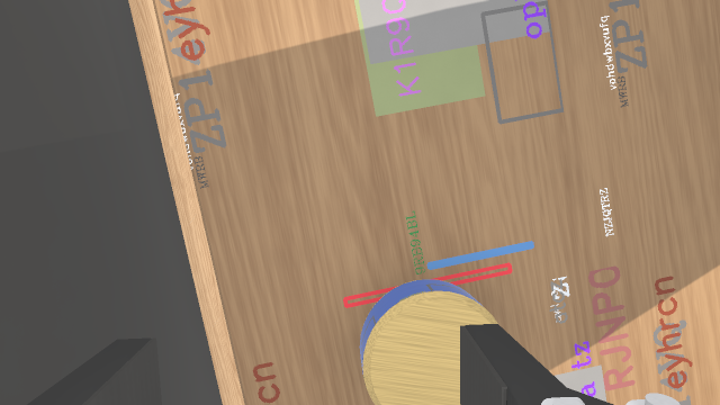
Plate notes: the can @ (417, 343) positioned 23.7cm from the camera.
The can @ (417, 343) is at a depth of 23.7cm.
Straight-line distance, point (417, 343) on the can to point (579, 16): 22.2cm.
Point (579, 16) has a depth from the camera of 26.4cm.
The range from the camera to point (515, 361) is 8.7cm.
